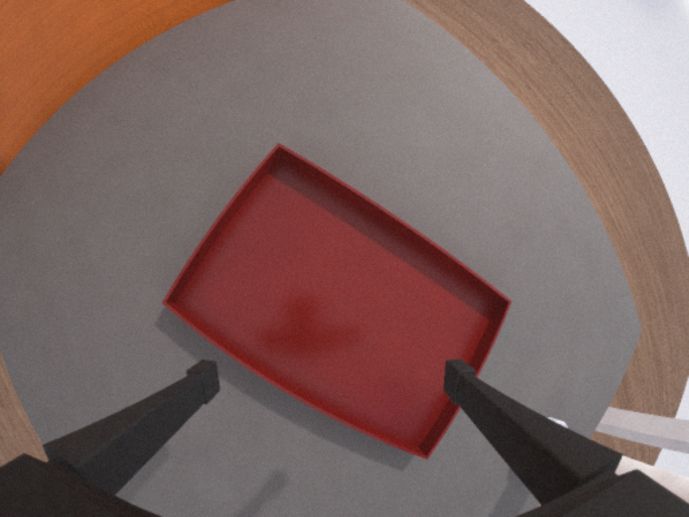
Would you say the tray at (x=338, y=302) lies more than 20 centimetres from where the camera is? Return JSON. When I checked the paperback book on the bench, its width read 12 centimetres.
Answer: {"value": true}
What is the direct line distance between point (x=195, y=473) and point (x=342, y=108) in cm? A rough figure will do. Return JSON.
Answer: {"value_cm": 41}
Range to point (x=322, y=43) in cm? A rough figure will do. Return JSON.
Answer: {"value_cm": 30}
